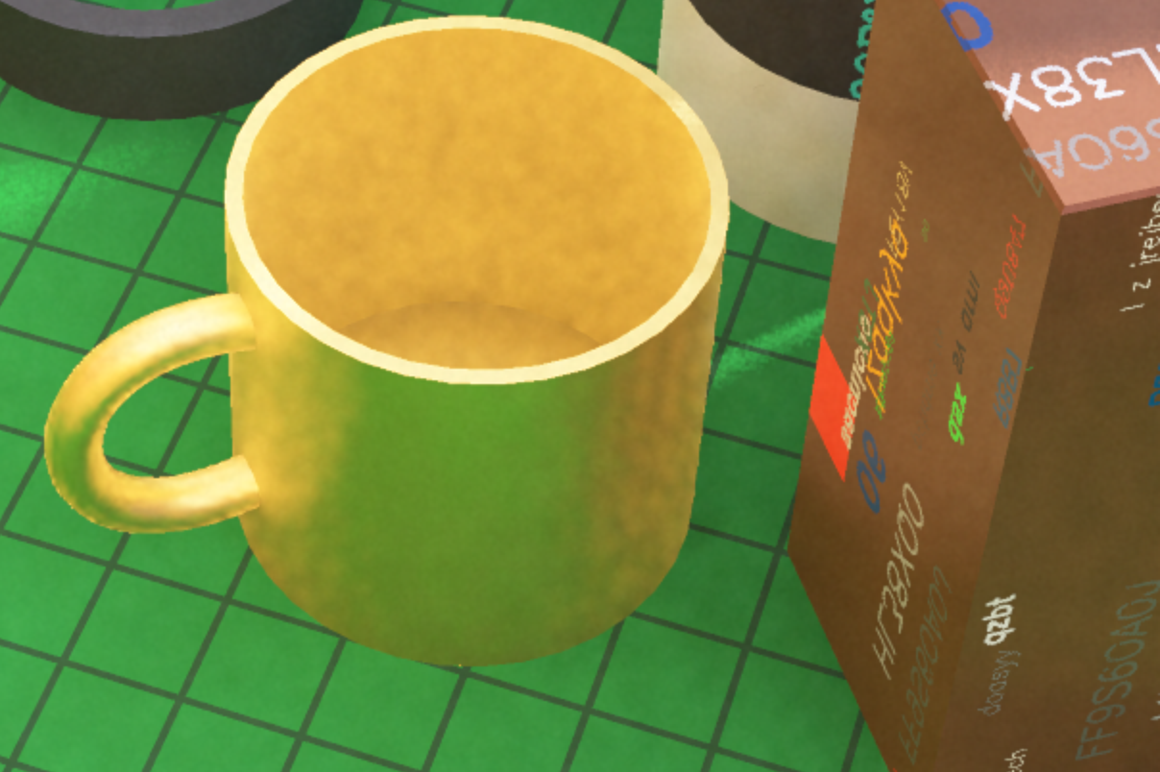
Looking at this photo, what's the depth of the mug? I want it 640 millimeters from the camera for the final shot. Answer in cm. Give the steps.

Real size ≈ 9.3 cm
Opposite edges: (226, 227), (699, 443)
Size in the image = sqrt((699 - 226)^2 + (443 - 227)^2) = 520 px
Focal length ≈ 3340 px
Depth = focal length * real size / size in the image = 3340 * 9.3 / 520 = 59.7 cm
